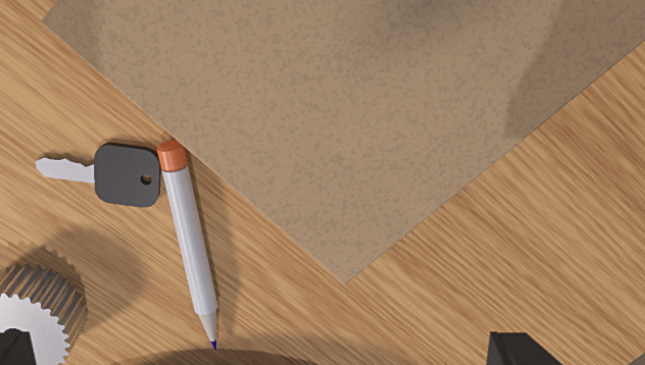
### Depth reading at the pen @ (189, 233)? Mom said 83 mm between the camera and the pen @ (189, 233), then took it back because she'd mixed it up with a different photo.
It's 221 mm away.

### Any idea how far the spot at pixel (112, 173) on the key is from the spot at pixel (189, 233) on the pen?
33 mm or so.

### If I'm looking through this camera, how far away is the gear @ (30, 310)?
Looks like 221 mm.

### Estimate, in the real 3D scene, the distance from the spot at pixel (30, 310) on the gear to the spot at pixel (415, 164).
About 142 mm apart.

